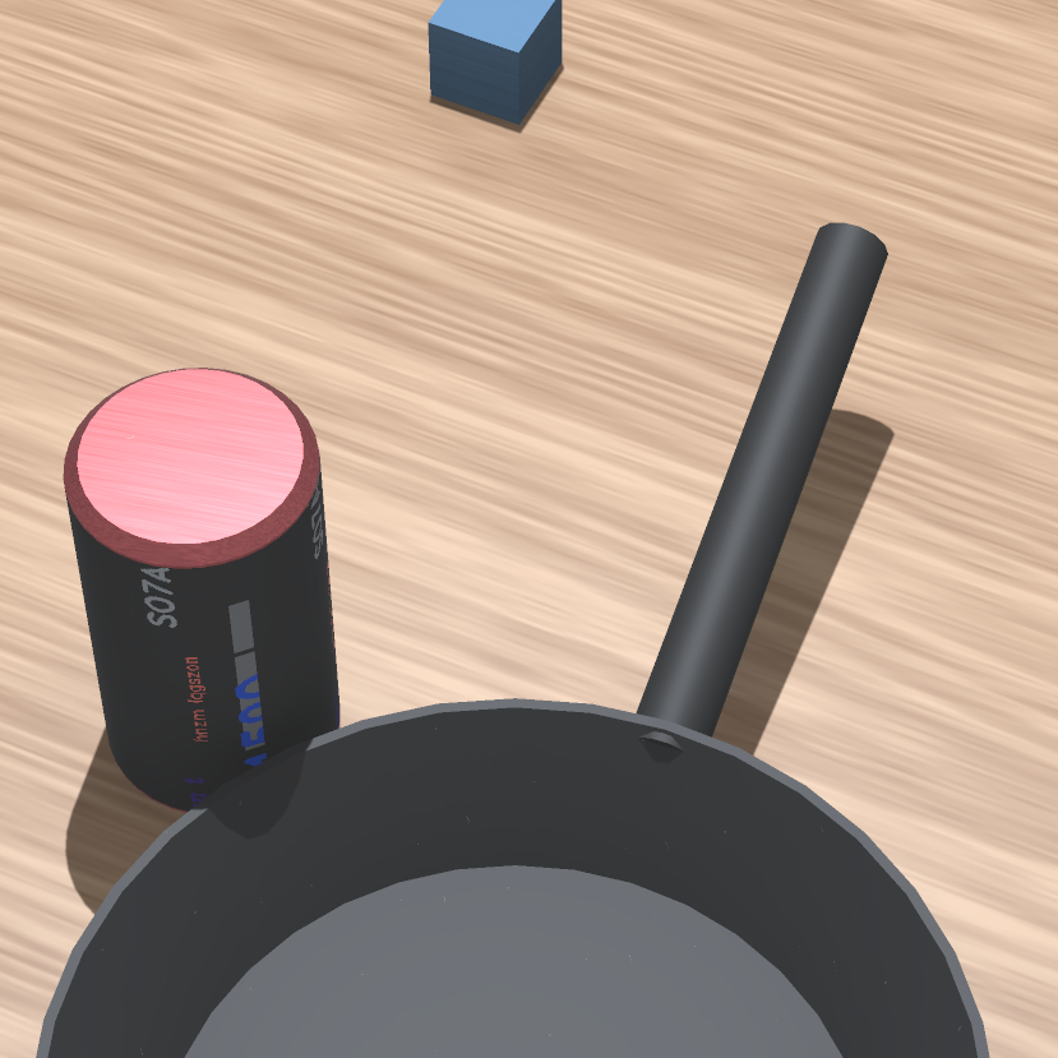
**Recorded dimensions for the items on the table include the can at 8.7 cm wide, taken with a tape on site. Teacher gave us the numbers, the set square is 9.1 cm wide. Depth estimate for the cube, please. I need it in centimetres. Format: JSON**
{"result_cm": 149.7}

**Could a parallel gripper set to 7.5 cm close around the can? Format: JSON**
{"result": false}

